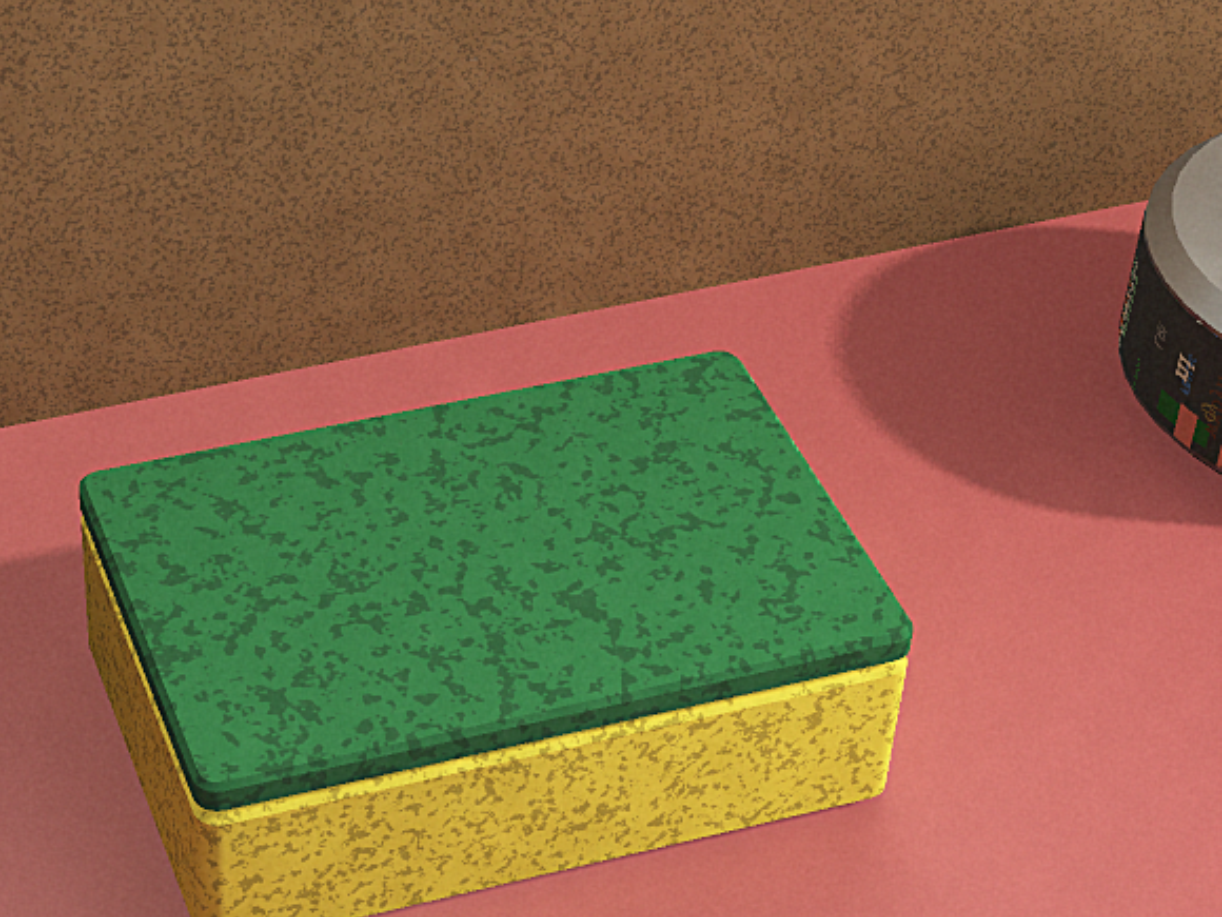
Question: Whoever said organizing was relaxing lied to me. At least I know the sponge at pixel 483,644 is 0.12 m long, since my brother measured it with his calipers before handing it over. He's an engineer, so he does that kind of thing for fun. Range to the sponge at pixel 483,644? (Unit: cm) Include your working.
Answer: Physical span = 12.0 cm (as stated)
Edge pixels: (117, 720), (860, 546)
Span in pixels = √((860 - 117)² + (720 - 546)²) = 763 px
Focal length ≈ 3130 px
Distance = focal length · physical span / span in pixels = 3130 · 12.0 / 763 = 49.2 cm
